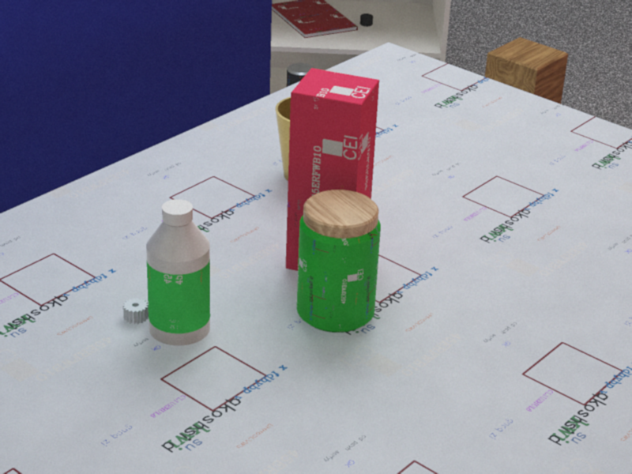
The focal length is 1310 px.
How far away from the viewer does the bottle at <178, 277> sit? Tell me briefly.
4.2 feet.

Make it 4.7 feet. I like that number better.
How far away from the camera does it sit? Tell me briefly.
Roughly 4.2 feet from the viewpoint.

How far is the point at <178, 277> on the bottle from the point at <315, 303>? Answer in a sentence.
I'd say 0.5 feet.

